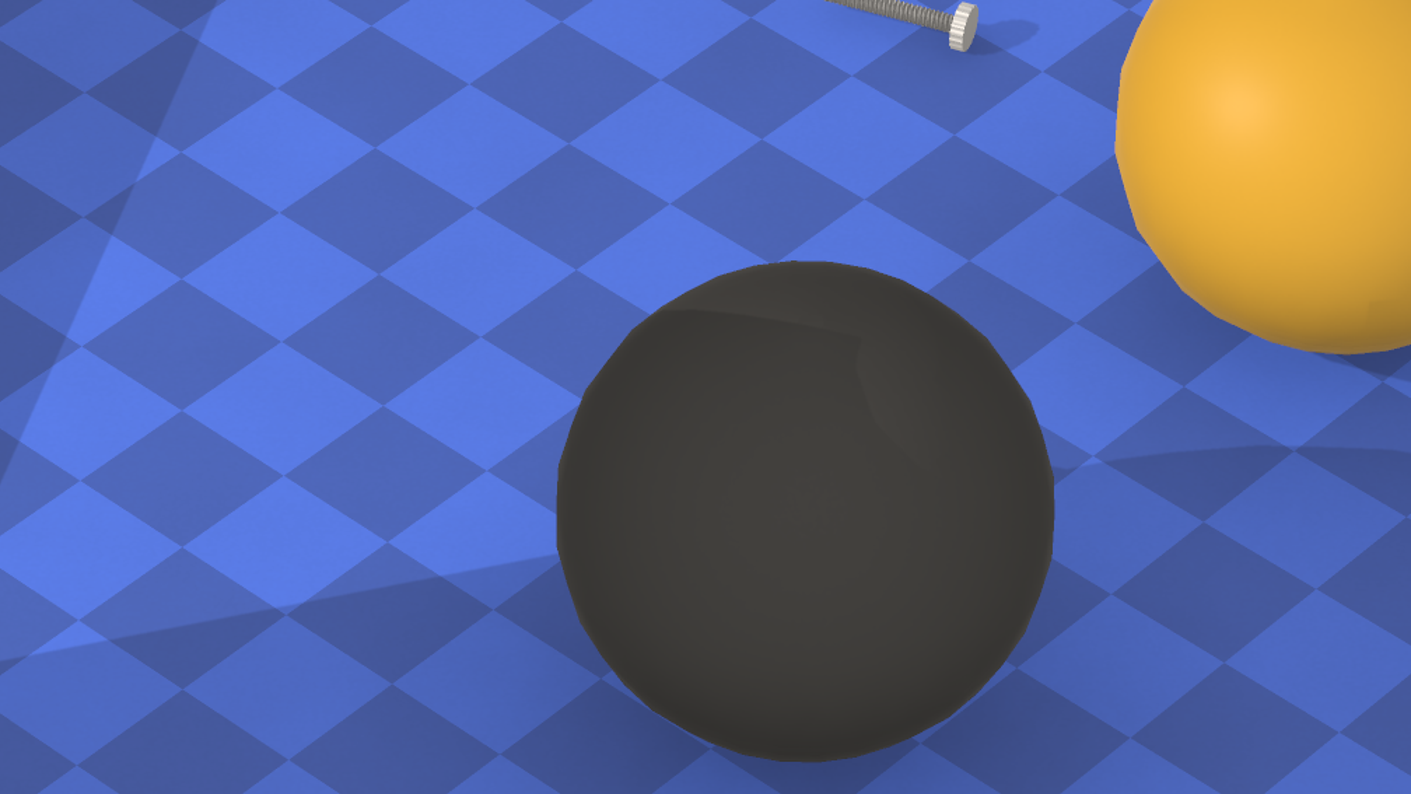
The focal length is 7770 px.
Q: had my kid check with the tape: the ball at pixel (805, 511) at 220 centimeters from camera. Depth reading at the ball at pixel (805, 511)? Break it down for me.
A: Depth ≈ 220.0 cm, as given
So the depth is 220.0 cm.
